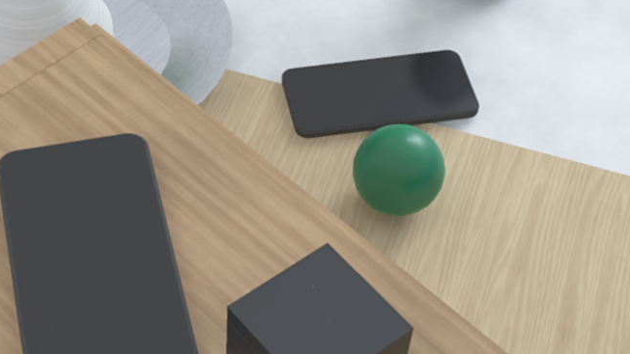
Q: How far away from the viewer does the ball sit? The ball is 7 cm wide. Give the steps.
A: Real size = 7.0 cm (given)
Edge pixels: (353, 170), (444, 170)
Size in the image = 444 - 353 = 91 px
Focal length: about 1290 px
Distance from the camera = focal length * real size / size in the image = 1290 * 7.0 / 91 = 99.2 cm
